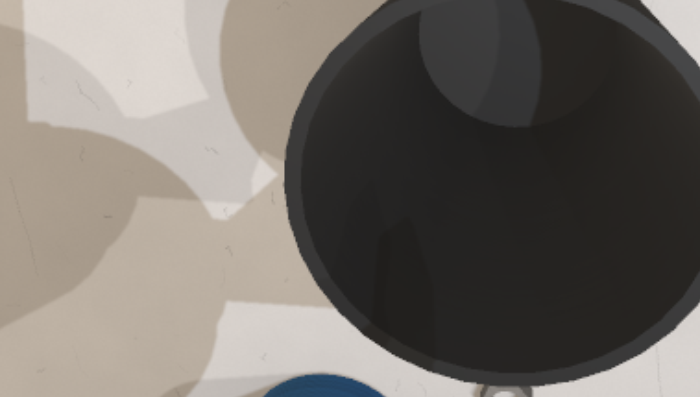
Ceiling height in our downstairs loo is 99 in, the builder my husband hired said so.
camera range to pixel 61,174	13 in.
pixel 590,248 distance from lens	9 in.
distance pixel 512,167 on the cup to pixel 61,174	5 in.
